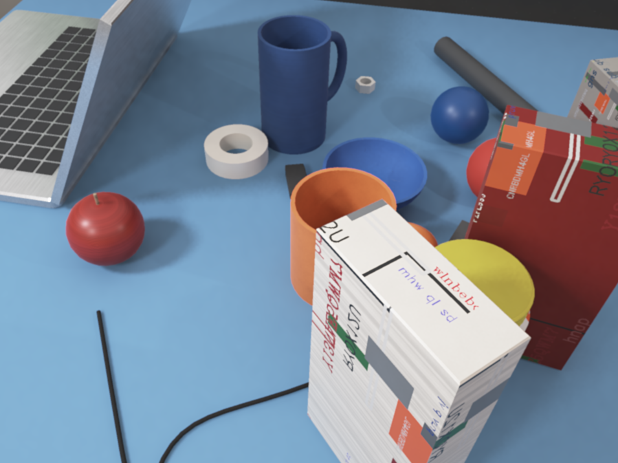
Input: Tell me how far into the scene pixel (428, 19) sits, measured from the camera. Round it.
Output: 79 cm
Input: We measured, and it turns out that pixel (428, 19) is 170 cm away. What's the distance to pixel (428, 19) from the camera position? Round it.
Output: 170 cm
